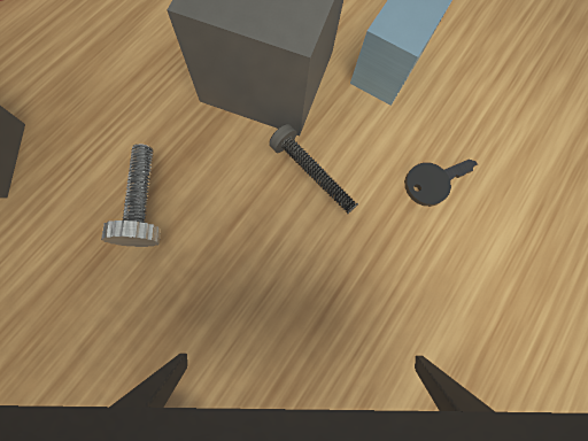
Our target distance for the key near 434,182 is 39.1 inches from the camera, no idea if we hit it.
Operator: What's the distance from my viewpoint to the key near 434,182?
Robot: 7 inches.
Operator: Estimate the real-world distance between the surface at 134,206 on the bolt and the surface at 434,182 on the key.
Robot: 5.9 inches.
